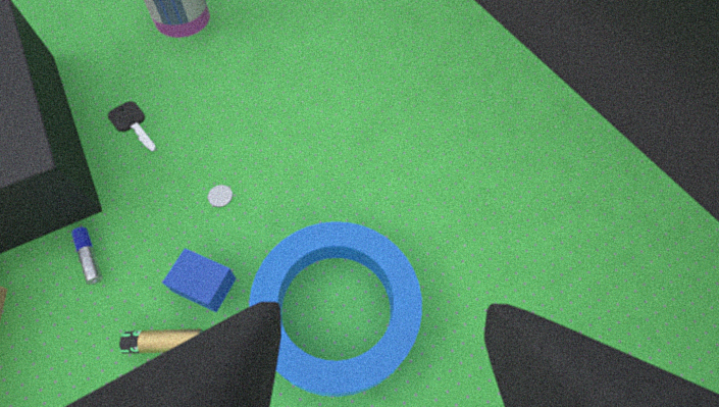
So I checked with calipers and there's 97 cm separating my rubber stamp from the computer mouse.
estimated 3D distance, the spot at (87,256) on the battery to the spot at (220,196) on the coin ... 10.1 cm
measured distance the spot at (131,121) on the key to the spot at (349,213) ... 20.5 cm
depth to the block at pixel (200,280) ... 29.7 cm
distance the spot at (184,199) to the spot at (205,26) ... 19.5 cm
